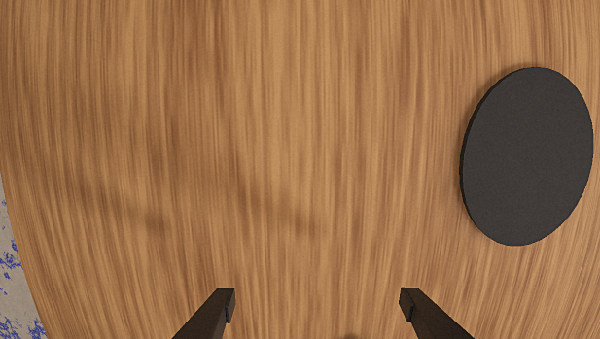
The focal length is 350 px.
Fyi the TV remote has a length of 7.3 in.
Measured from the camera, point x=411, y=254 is 6.8 in away.
